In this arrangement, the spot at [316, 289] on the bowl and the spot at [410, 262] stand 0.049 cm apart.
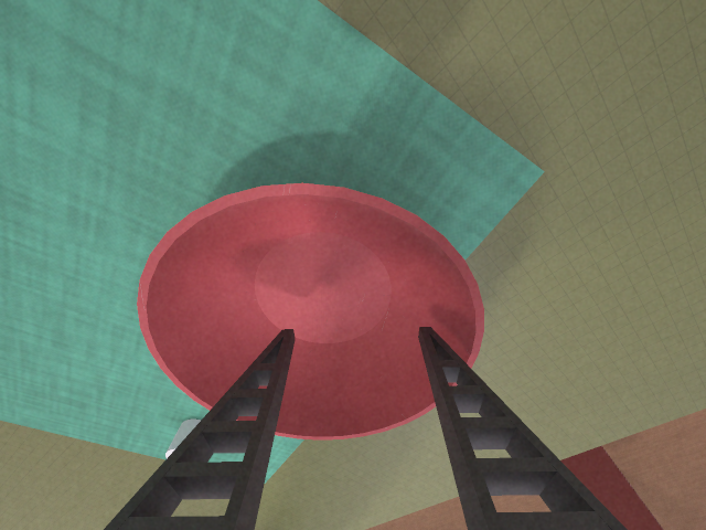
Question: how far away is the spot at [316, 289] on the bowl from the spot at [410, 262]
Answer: Roughly 0.049 meters. The 0.049 cm figure must have the wrong number or unit.

